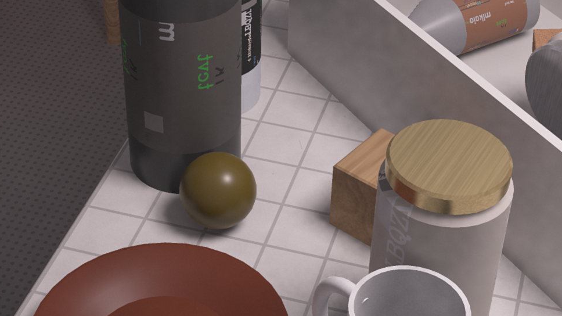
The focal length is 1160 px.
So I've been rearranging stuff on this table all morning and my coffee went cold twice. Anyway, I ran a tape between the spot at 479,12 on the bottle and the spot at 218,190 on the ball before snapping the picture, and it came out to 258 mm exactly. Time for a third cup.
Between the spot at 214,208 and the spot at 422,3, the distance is 244 mm.
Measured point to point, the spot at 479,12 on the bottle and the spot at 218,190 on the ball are 258 mm apart.
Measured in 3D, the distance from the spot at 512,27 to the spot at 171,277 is 330 mm.
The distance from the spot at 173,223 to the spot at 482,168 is 218 mm.
